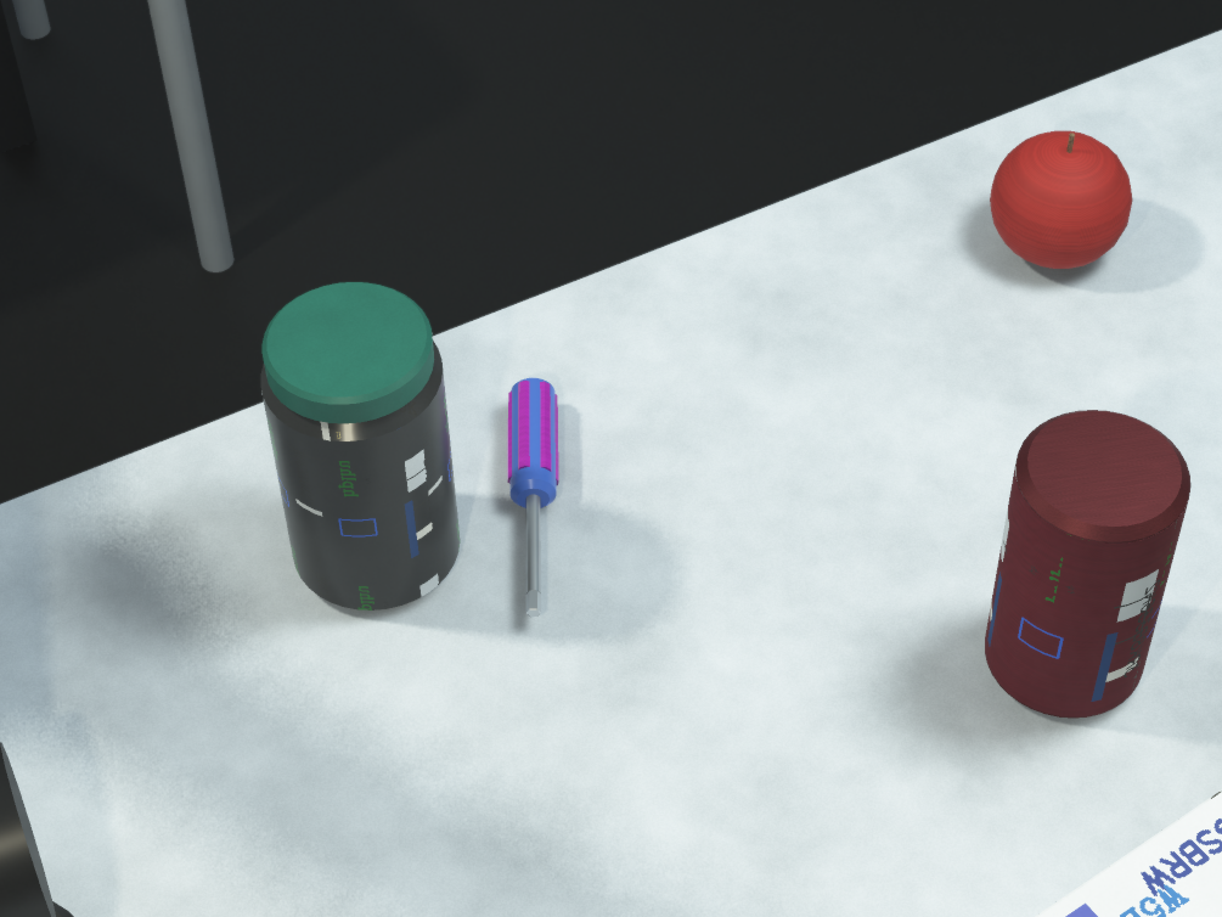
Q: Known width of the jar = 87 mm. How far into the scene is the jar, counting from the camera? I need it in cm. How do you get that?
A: Actual size = 8.7 cm, as given
Endpoints: (274, 455), (448, 436)
Size in the image = sqrt((448 - 274)^2 + (455 - 436)^2) = 175 px
Focal length: about 2330 px
Depth = focal length * actual size / size in the image = 2330 * 8.7 / 175 = 115.8 cm
